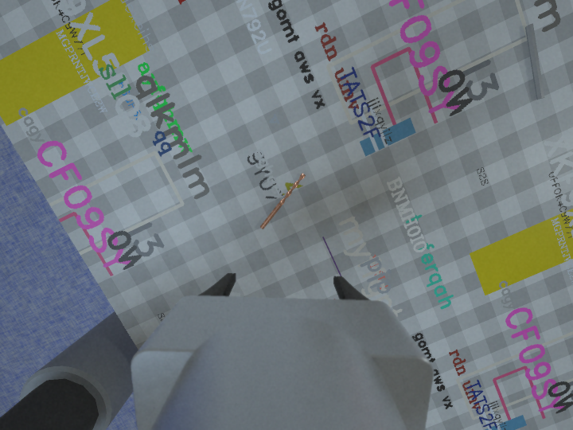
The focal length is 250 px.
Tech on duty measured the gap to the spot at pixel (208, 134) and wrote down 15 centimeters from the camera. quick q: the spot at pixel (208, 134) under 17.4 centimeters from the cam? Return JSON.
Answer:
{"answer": true}
